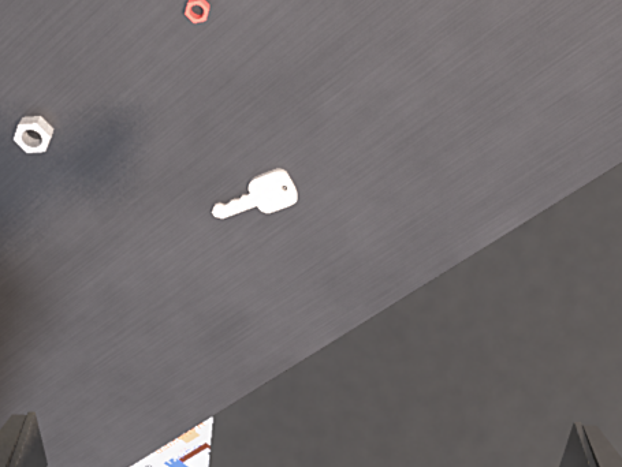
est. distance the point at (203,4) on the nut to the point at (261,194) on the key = 0.108 meters
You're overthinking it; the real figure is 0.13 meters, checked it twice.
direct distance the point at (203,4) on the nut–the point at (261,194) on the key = 0.13 meters
